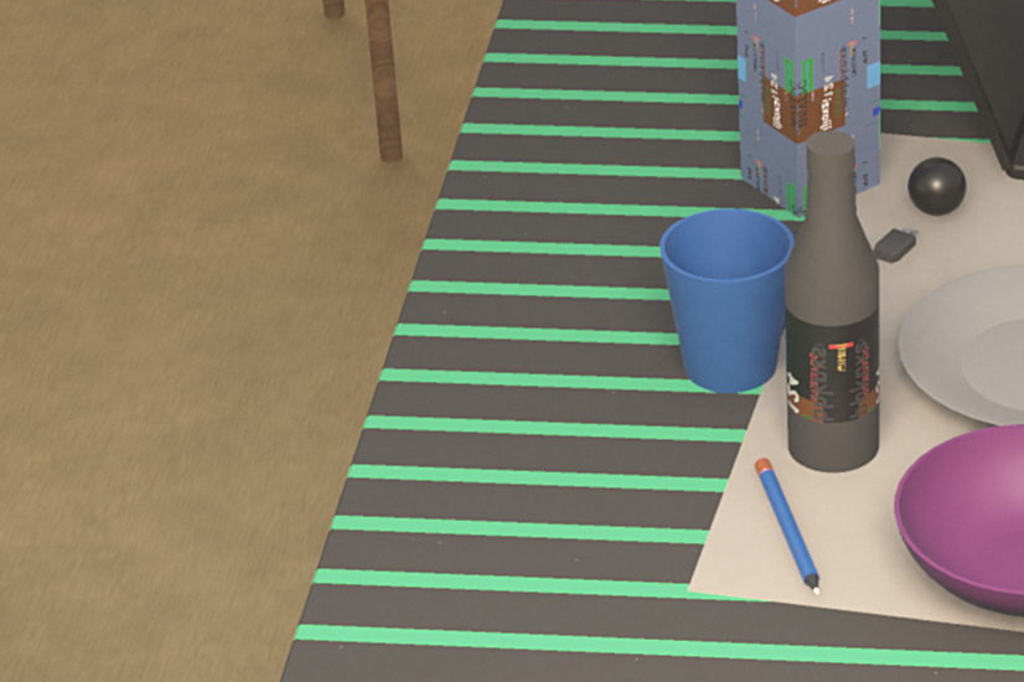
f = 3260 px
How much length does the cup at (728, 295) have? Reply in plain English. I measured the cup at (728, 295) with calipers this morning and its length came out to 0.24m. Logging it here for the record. That's given as 0.24m.
